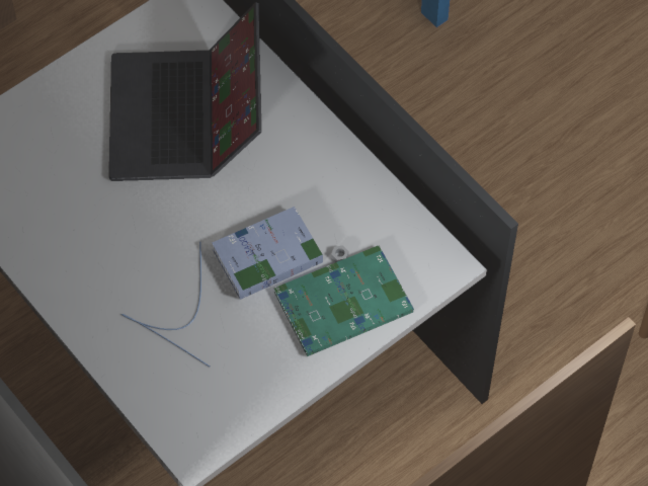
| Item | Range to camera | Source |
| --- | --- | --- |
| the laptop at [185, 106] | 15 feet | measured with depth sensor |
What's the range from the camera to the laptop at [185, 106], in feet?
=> I'll go with the given 15 feet.
